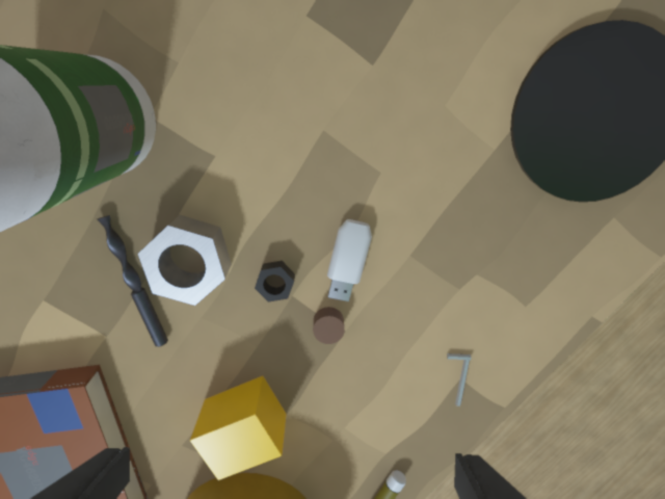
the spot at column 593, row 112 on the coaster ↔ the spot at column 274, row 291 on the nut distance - 188 millimeters.
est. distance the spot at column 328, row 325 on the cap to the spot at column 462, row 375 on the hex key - 92 millimeters.
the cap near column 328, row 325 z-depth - 258 millimeters.
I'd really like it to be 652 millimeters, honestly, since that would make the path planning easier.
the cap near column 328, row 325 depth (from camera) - 258 millimeters.
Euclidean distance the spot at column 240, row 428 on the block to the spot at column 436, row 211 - 159 millimeters.
